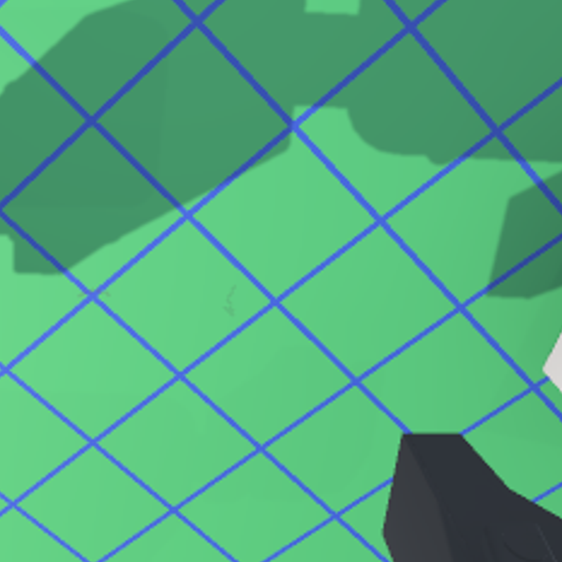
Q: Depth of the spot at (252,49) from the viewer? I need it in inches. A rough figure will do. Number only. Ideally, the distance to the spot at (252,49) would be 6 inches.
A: 4
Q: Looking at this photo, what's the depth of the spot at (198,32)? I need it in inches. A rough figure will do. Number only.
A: 4
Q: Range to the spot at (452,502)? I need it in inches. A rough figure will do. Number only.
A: 4
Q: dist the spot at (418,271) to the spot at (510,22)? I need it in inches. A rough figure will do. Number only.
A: 2
